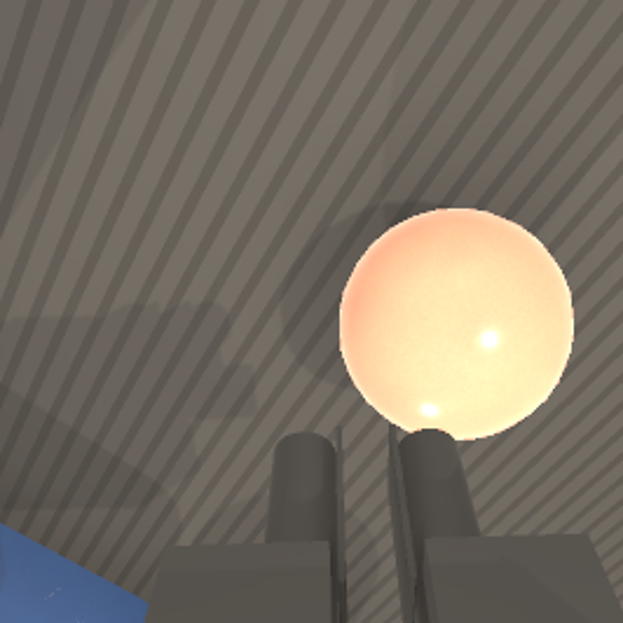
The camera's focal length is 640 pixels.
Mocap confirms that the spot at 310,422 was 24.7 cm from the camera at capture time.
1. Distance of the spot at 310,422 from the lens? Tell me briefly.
Depth: 24.7 cm.
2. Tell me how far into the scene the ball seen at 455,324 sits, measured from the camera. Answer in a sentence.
The depth is 15.3 cm.
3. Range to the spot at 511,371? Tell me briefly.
15.5 cm.
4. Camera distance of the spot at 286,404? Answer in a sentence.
The depth is 24.3 cm.
